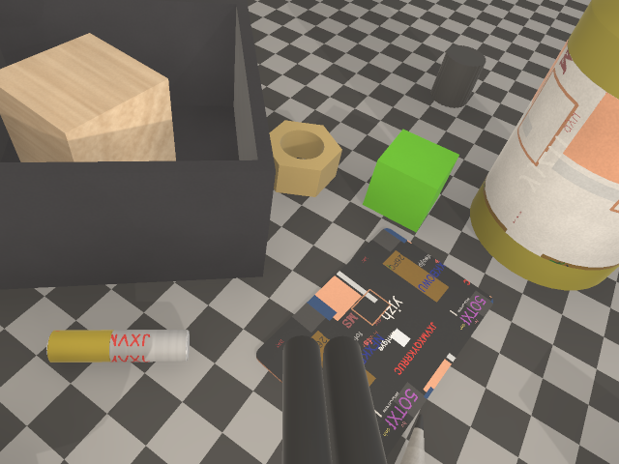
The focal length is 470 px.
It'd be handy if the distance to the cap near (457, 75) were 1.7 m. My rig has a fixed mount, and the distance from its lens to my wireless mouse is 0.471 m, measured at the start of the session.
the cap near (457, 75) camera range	0.268 m.
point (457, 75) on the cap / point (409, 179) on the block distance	0.104 m.
